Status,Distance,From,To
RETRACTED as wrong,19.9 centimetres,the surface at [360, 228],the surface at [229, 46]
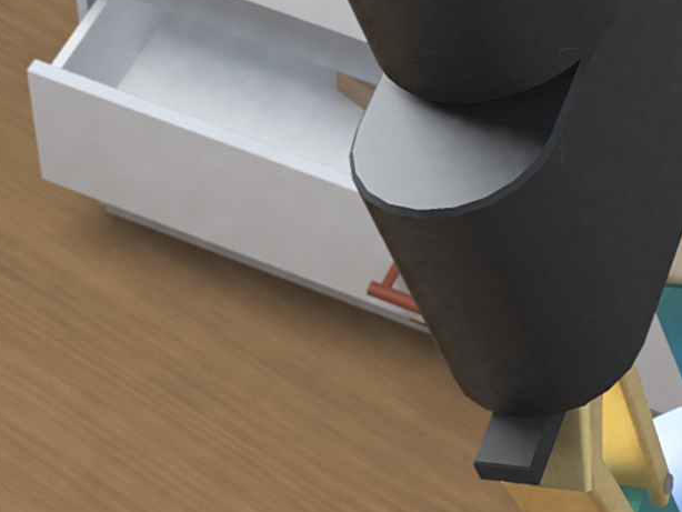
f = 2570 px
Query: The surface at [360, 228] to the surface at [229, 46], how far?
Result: Roughly 27.9 centimetres.
